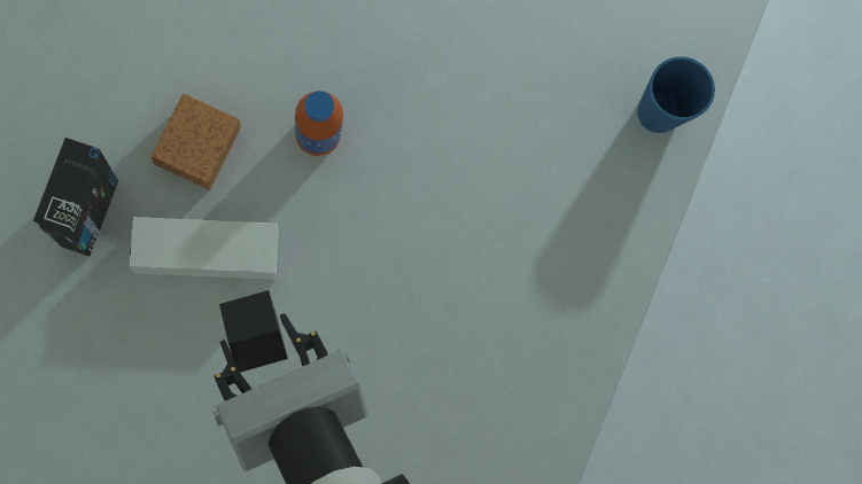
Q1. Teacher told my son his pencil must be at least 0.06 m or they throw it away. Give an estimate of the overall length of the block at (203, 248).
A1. Roughly 0.16 m.

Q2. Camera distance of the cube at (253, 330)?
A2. Roughly 1.42 m.

